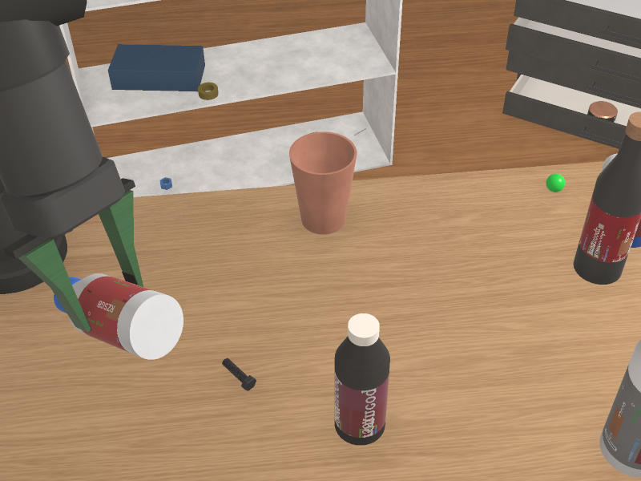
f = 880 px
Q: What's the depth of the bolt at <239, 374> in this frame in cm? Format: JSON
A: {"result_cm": 98.4}
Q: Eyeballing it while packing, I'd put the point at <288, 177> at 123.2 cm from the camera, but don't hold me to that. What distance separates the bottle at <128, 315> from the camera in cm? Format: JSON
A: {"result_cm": 62.9}
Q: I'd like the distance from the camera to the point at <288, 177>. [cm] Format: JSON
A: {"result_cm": 252.6}
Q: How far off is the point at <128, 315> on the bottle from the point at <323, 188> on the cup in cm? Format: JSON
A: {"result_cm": 49.4}
